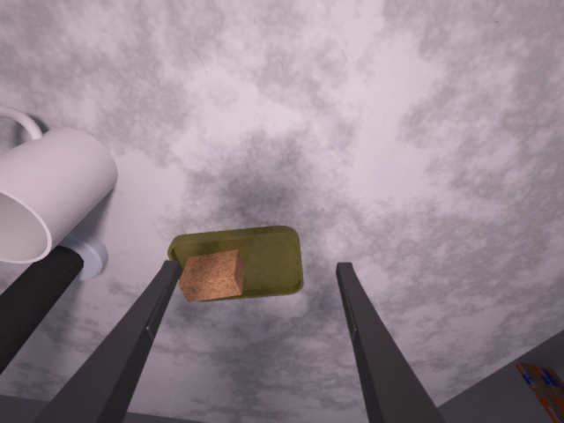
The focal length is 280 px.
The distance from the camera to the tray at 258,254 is 390 millimeters.
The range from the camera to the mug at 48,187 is 229 millimeters.
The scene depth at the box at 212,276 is 351 millimeters.
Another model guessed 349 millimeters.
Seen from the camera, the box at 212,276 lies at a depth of 351 millimeters.
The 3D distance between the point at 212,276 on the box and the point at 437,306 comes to 371 millimeters.
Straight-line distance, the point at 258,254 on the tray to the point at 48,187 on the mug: 239 millimeters.
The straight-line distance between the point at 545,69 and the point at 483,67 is 60 millimeters.
